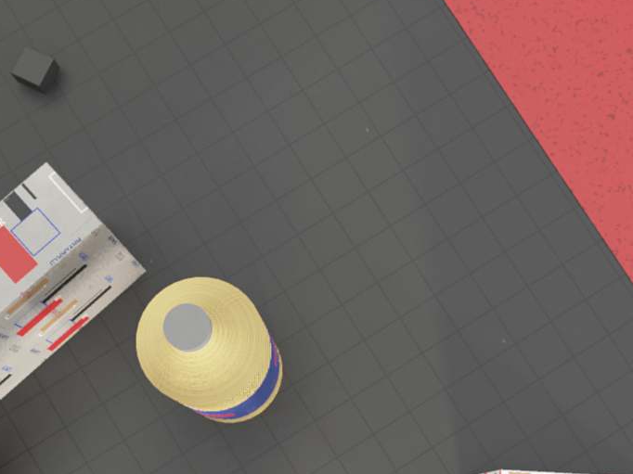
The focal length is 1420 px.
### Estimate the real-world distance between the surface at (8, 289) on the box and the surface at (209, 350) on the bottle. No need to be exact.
17 cm.

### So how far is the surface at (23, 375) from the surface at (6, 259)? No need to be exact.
21 cm.

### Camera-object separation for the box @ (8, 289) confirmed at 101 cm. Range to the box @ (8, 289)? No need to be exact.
101 cm.

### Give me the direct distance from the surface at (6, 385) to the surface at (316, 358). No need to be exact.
26 cm.

